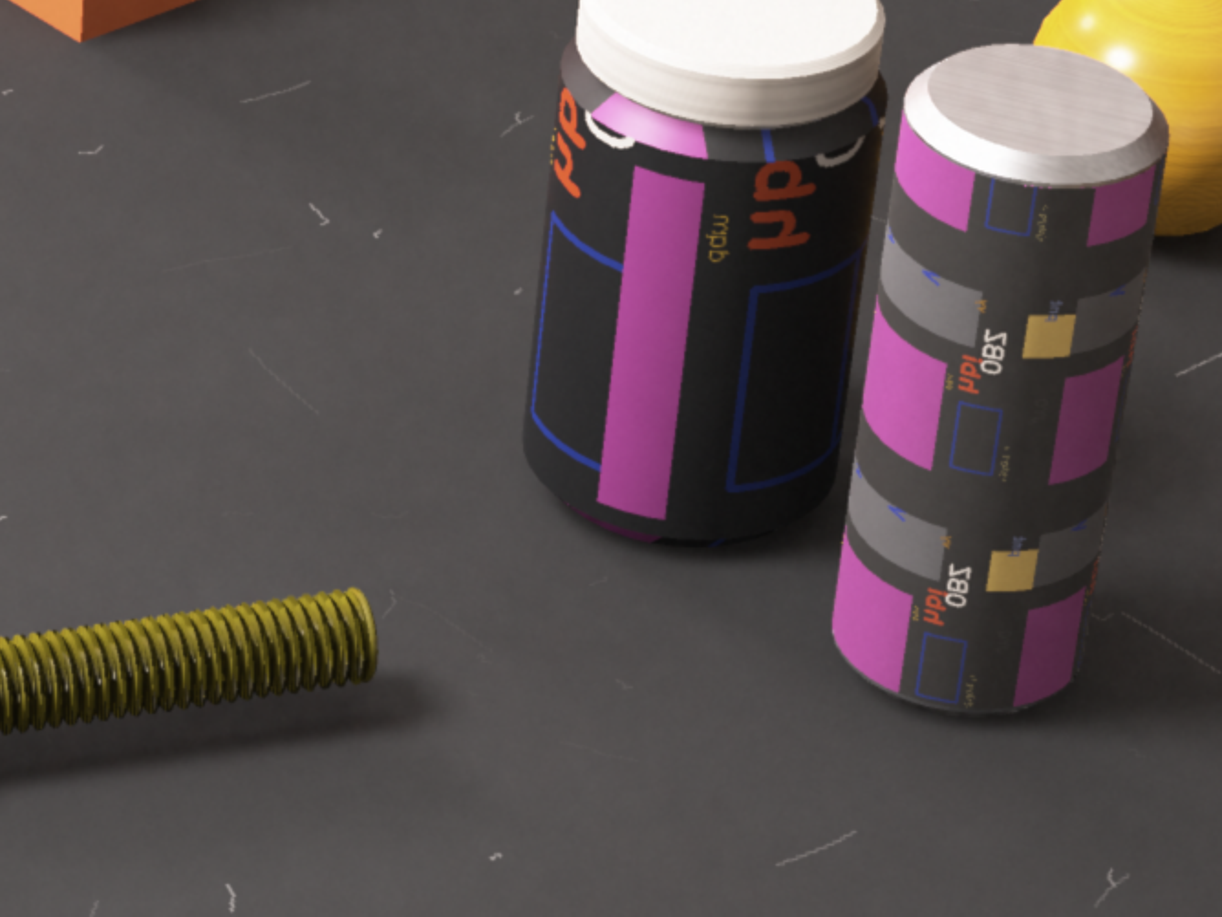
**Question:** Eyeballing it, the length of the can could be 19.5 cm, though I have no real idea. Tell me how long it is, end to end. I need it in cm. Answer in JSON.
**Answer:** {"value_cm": 14}

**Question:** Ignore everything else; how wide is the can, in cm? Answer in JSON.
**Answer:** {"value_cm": 5.2}

